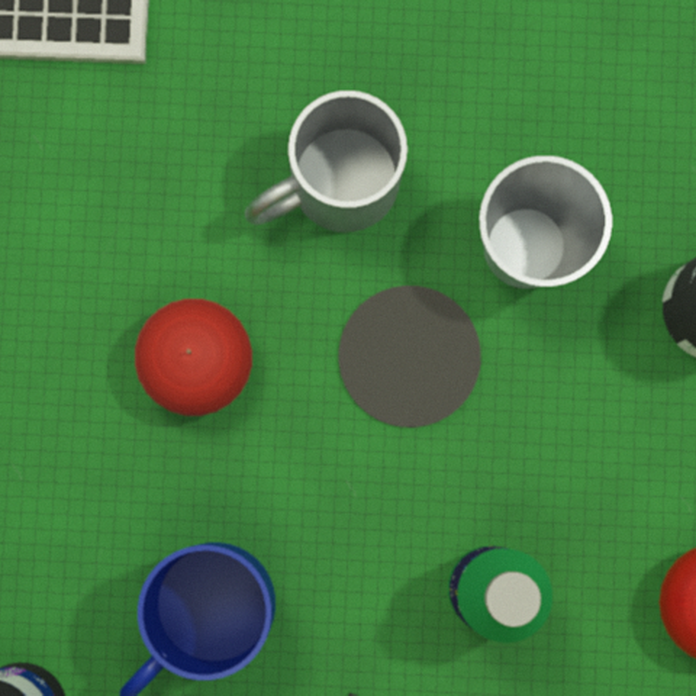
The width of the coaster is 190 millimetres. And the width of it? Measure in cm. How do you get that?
Actual span = 19.0 cm (as stated)
No estimate is needed, so the answer is 19.0 cm.
